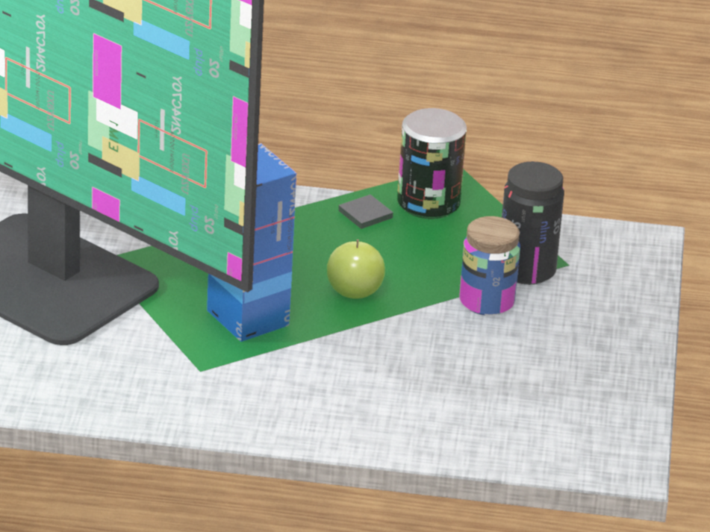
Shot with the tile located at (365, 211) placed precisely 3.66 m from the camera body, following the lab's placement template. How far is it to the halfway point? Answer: It works out to 1.83 m.
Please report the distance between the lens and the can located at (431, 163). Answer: Seen from the camera, the can located at (431, 163) lies at a depth of 3.62 m.
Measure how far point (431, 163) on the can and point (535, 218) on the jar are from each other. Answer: Straight-line distance, point (431, 163) on the can to point (535, 218) on the jar: 0.17 m.
